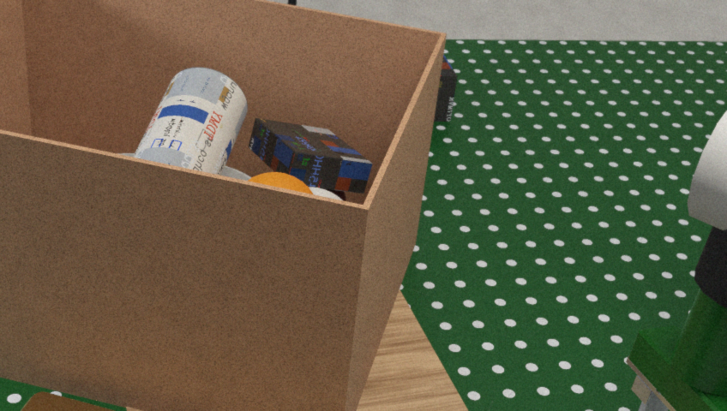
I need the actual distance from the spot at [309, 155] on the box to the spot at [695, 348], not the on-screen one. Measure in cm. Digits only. 36.6
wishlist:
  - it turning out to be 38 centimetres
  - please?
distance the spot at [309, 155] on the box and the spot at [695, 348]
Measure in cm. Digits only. 36.6
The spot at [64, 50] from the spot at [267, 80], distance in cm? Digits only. 20
